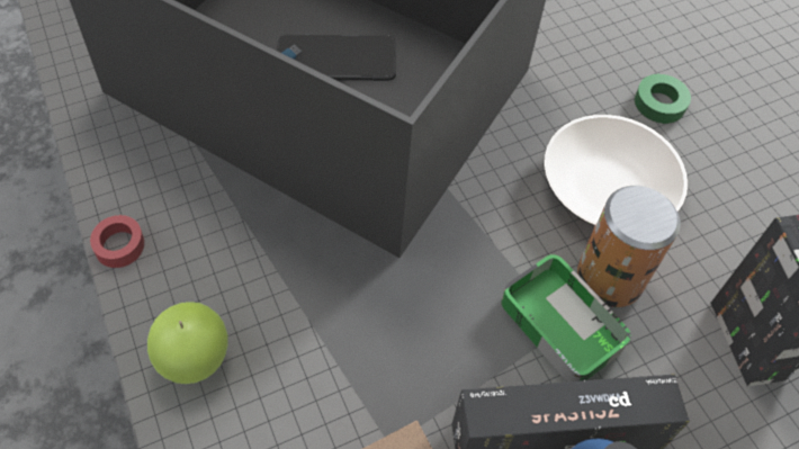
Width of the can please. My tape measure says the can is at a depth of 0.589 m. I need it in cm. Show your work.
Depth: about 58.9 cm (given)
Opposite edges: (596, 226), (658, 264)
Span in pixels = sqrt((658 - 596)^2 + (264 - 226)^2) = 73 px
Focal length: about 840 px
Physical span = depth * span in pixels / focal length = 58.9 * 73 / 840 = 5.1 cm
